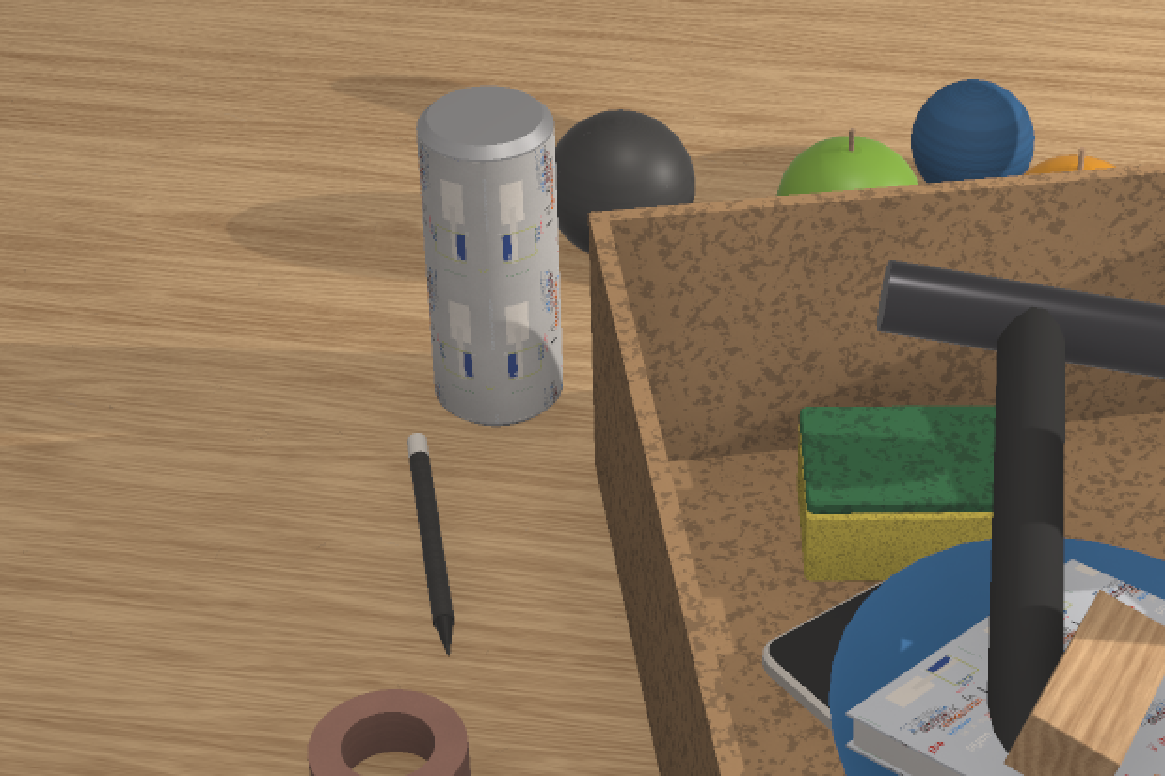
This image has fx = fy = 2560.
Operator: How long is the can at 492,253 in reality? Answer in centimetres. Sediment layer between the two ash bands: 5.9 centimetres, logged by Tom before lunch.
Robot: 13.9
